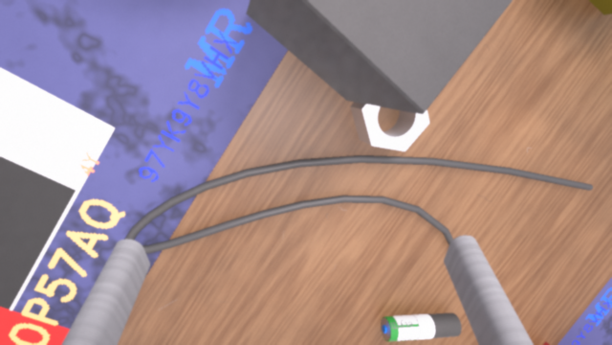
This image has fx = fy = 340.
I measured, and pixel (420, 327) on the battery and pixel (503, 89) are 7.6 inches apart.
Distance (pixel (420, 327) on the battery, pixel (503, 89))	7.6 inches
